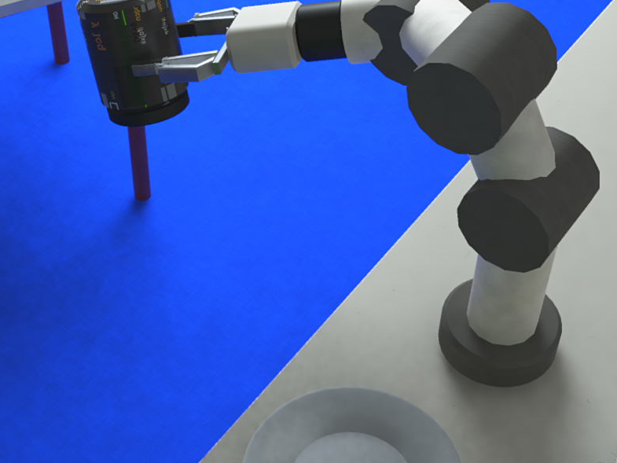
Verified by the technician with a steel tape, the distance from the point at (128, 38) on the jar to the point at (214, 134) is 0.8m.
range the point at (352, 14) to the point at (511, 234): 0.194m
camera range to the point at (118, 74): 0.891m
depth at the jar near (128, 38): 0.878m
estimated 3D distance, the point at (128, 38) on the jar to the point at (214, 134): 0.8m
